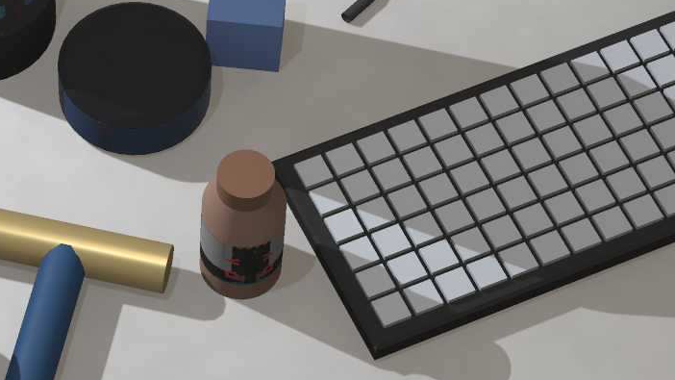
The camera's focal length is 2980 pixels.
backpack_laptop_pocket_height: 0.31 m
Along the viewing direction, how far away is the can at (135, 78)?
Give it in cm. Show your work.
Actual size: about 8.3 cm
Edge pixels: (59, 78), (211, 78)
Size in pixels = 211 - 59 = 152 px
Depth = focal length * actual size / size in pixels = 2980 * 8.3 / 152 = 162.7 cm
